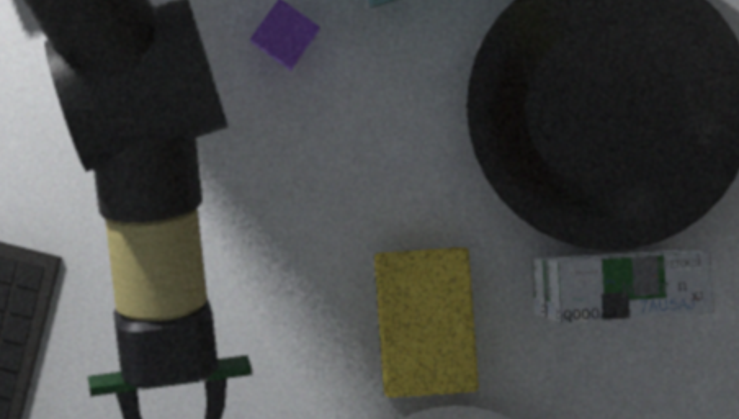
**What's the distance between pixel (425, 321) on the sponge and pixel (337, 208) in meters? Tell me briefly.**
~0.1 metres

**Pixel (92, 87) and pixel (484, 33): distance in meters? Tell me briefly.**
About 0.46 metres, straight-line.

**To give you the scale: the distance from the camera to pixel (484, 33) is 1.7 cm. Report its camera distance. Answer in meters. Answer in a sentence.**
I think there's been a mix-up: it looks like 1.67 metres, not 1.7 cm.

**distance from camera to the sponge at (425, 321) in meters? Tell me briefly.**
About 1.63 metres from the camera.

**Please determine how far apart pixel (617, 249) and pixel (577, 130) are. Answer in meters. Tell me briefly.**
~0.09 metres

